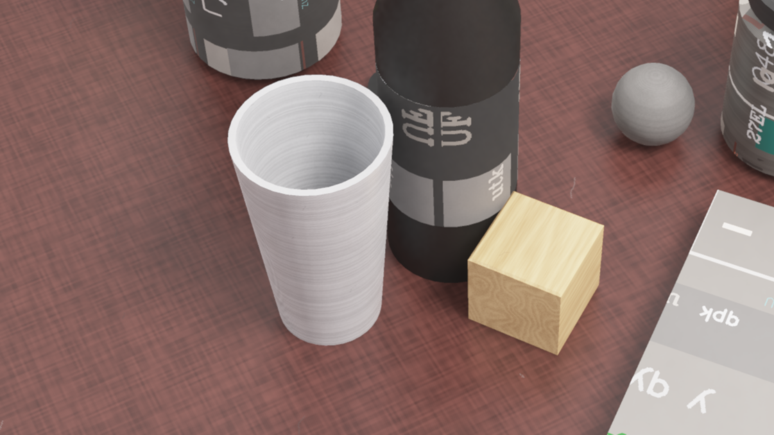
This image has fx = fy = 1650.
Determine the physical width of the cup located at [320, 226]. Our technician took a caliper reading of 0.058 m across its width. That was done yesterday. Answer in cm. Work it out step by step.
Actual size: about 5.8 cm (given)
Answer: 5.8 cm
